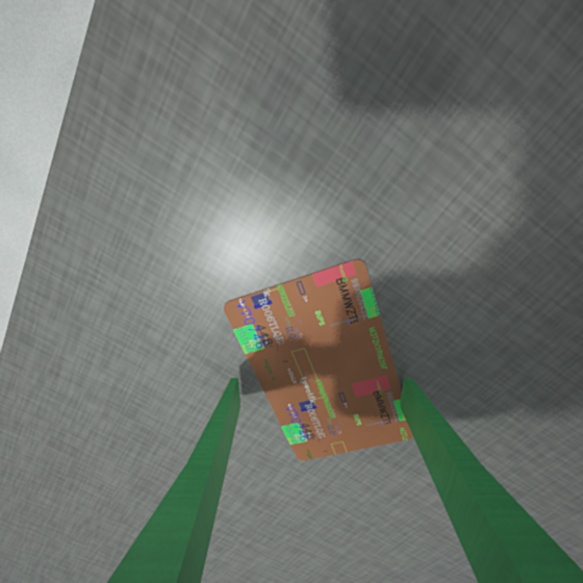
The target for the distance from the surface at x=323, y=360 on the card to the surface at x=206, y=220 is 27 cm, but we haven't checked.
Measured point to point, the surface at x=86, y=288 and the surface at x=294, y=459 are 11.6 cm apart.
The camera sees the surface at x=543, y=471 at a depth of 12.5 cm.
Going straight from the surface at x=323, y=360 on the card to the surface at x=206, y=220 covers 6.8 cm.
